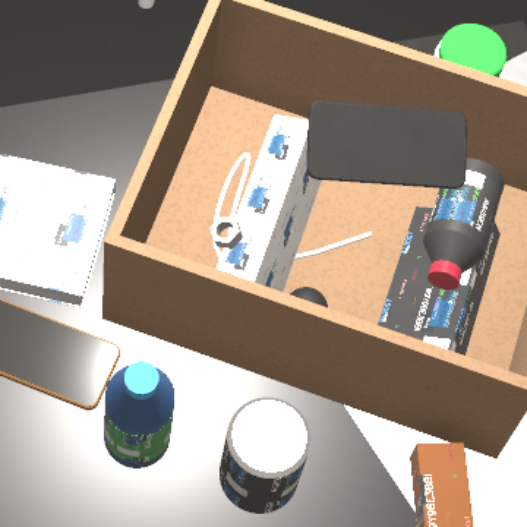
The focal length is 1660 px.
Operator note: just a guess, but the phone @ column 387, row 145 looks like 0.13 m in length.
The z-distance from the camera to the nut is 1.54 m.
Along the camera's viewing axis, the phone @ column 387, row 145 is 1.58 m out.
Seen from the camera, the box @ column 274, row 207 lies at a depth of 1.57 m.
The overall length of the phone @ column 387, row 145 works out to 0.15 m.
